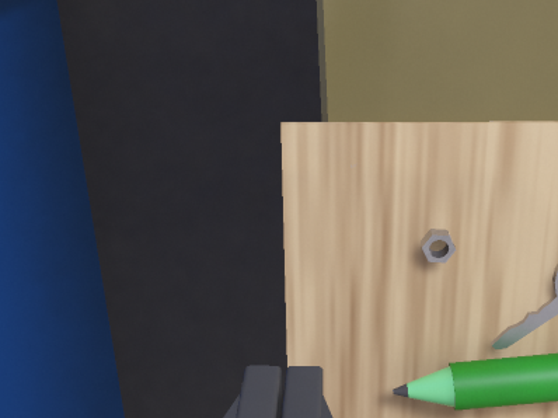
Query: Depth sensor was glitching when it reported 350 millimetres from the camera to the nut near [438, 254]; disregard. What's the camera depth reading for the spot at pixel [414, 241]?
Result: about 252 millimetres
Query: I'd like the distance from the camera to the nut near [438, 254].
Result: about 250 millimetres
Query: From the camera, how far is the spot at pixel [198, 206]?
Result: about 1069 millimetres
